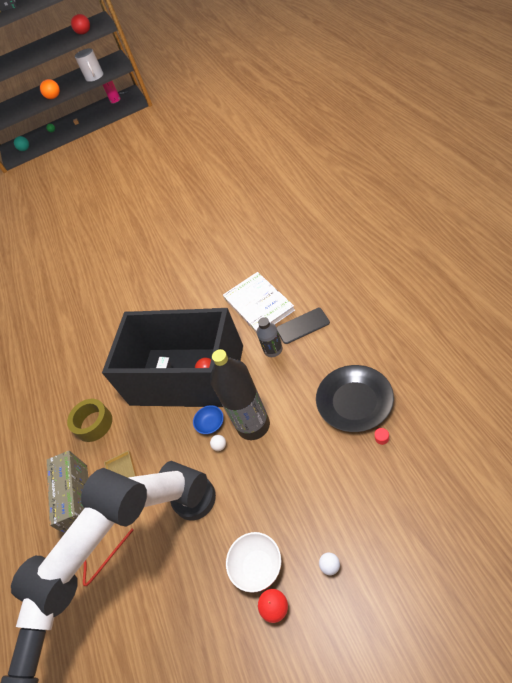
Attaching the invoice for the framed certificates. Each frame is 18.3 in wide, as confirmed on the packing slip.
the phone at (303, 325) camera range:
57.4 in.
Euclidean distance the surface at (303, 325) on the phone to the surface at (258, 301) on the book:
6.5 in.
